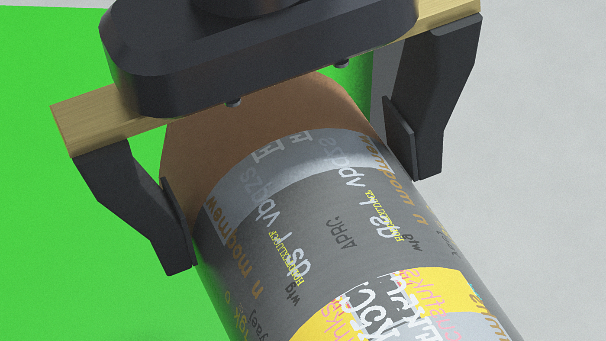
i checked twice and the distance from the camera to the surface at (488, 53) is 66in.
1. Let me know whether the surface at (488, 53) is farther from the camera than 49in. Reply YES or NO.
YES.
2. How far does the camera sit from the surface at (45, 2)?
The depth is 69in.
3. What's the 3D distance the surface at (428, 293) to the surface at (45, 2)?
It comes to 59.7in.
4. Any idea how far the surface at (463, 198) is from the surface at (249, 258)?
I get 48.9in.
